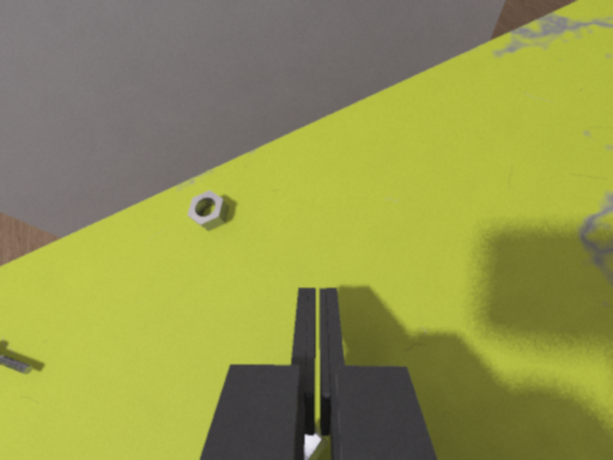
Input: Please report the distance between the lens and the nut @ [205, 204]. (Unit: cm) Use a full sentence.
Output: The nut @ [205, 204] has a depth from the camera of 12.6 centimeters.
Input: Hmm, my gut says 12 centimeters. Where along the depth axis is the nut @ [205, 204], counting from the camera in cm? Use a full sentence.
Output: The nut @ [205, 204] sits 12.6 centimeters from the camera.
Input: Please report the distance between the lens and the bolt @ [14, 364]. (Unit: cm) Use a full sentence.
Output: The distance from the camera to the bolt @ [14, 364] is 10.9 centimeters.
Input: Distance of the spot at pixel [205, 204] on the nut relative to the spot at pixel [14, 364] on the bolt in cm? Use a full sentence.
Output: The Euclidean distance from the spot at pixel [14, 364] on the bolt to the spot at pixel [205, 204] on the nut measures 8.6 centimeters.
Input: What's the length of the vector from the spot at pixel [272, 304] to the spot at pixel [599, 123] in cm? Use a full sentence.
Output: Between the spot at pixel [272, 304] and the spot at pixel [599, 123], the distance is 13.6 centimeters.
